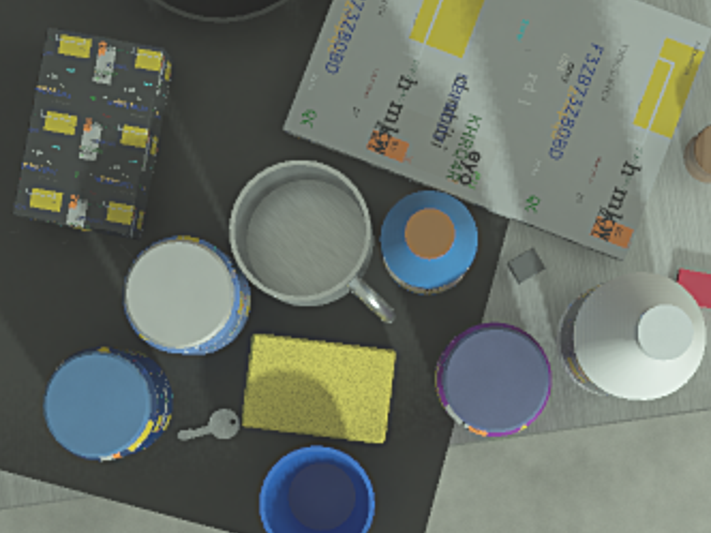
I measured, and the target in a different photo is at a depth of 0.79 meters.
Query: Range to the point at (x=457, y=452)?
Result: 2.08 meters
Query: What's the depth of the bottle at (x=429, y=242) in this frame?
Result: 1.27 meters
